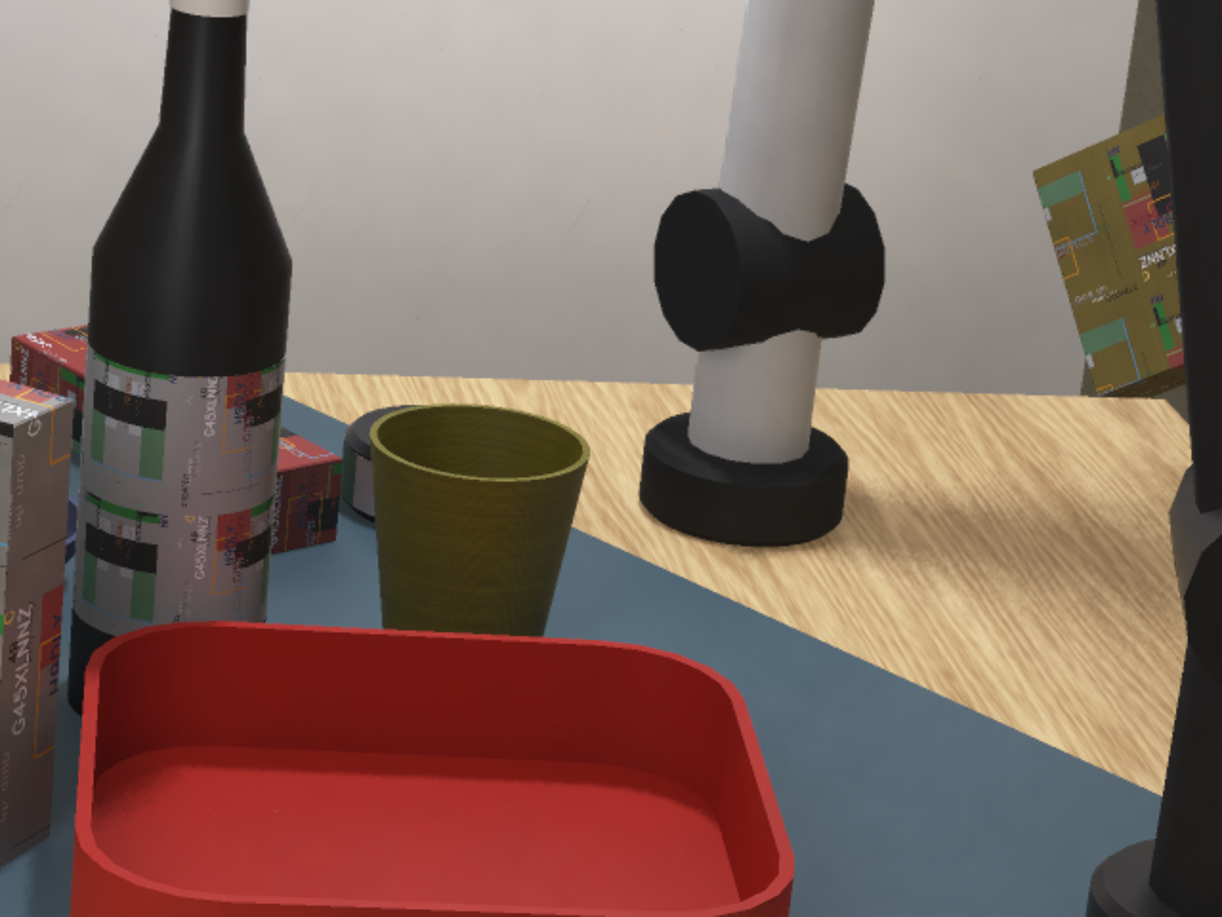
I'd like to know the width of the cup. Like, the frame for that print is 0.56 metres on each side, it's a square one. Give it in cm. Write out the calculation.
Depth ≈ 158.8 cm
Edge pixels: (374, 514), (571, 523)
Span in pixels = √((571 - 374)² + (523 - 514)²) = 197 px
Focal length ≈ 3900 px
Real span = depth · span in pixels / focal length = 158.8 · 197 / 3900 = 8.0 cm
